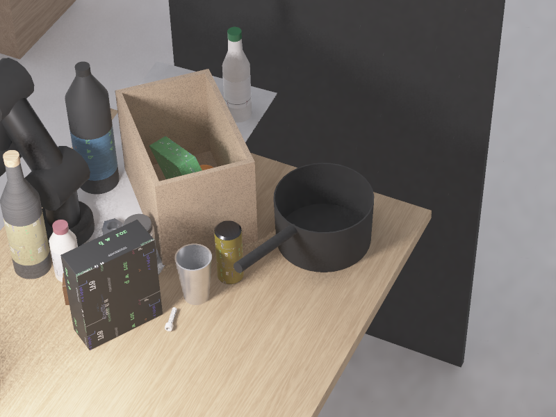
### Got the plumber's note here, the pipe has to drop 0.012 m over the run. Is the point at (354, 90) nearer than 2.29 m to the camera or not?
No.

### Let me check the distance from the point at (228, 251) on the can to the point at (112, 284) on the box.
The distance is about 0.25 m.

